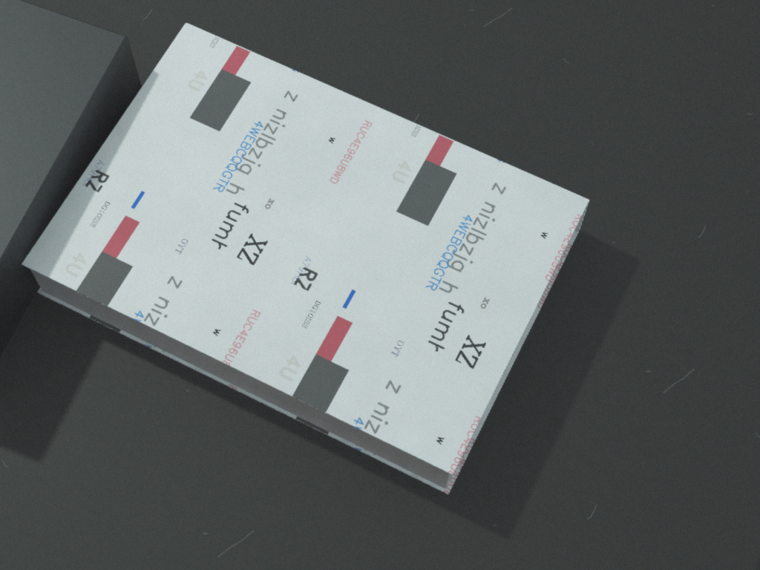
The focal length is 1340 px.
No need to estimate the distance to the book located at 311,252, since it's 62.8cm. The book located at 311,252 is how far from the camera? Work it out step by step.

Depth = 62.8 cm (from the question)
No estimate is needed, so the answer is 62.8 cm.
